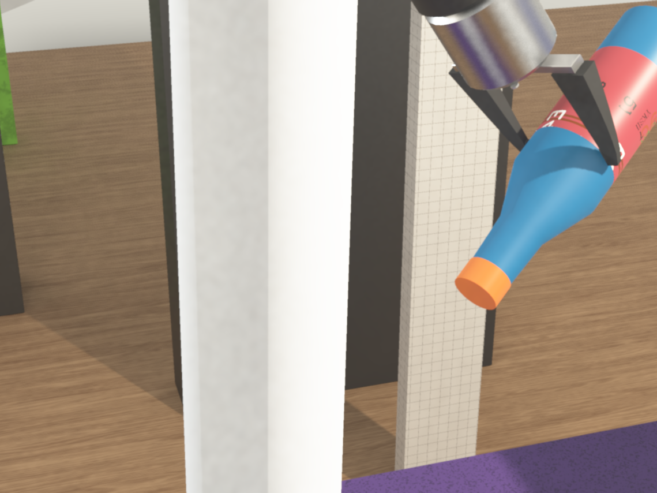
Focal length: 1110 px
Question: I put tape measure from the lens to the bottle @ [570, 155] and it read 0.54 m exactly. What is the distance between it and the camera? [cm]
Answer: 54 centimeters

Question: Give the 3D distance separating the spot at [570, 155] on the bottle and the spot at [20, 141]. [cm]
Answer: 262.5 centimeters

